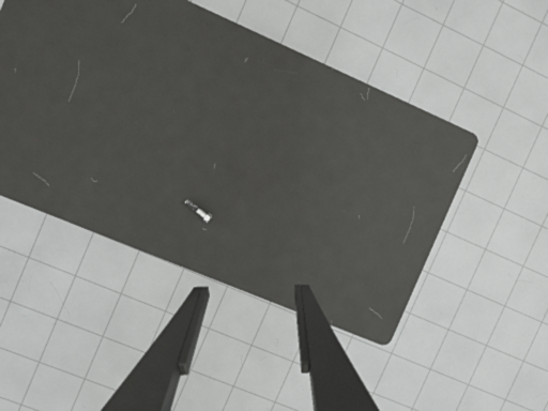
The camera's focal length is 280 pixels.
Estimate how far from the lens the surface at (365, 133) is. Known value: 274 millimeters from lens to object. 274 millimeters
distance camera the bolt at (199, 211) about 263 millimeters
